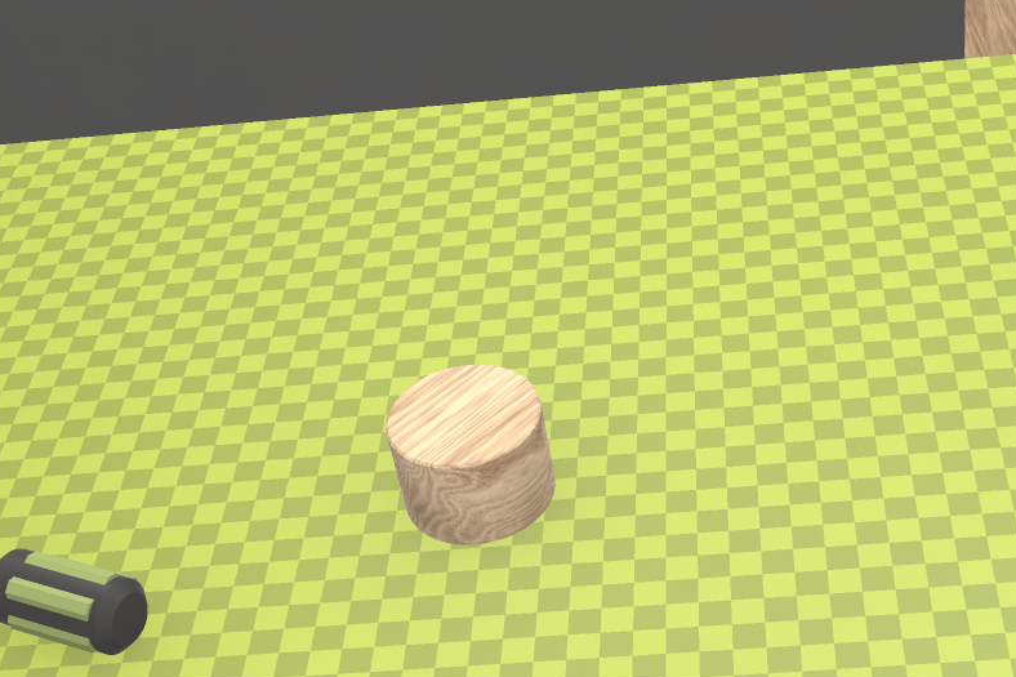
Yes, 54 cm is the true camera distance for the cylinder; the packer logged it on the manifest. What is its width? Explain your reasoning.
Depth: about 54.0 cm (your figure)
Edges: (397, 473), (547, 435)
Size in pixels = sqrt((547 - 397)^2 + (473 - 435)^2) = 155 px
Focal length: about 1770 px
Actual size = depth * size in pixels / focal length = 54.0 * 155 / 1770 = 4.7 cm
